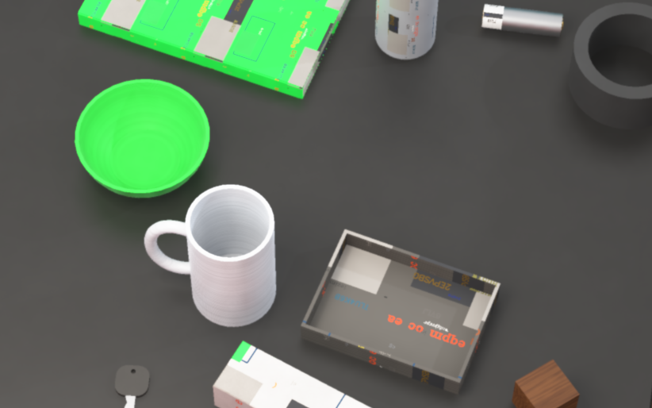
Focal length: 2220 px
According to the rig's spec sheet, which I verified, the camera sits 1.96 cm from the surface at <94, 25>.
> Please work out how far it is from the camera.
It looks closer to 1.96 meters, so I'd double-check that 1.96 cm.
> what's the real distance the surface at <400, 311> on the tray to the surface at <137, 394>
0.23 meters
